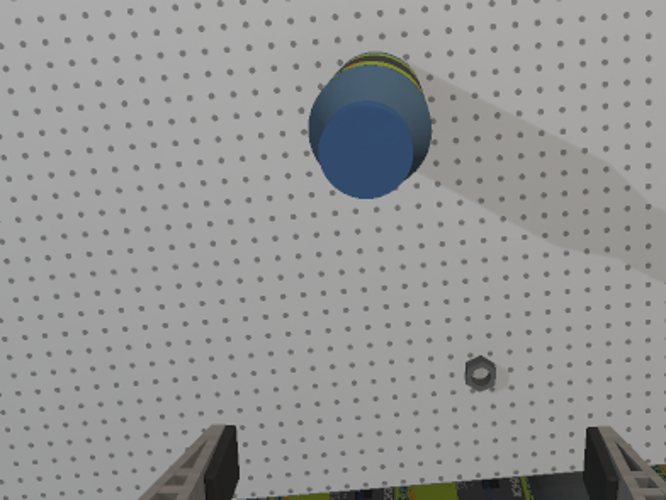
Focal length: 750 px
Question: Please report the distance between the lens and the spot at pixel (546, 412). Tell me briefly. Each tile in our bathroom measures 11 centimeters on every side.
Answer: Close to 42.1 centimeters.

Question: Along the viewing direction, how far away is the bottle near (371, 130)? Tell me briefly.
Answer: Somewhere near 23.3 centimeters.

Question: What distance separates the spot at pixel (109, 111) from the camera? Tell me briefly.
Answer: 38.6 centimeters from the camera.

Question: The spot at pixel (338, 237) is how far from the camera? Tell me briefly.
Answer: Depth: 39.8 centimeters.

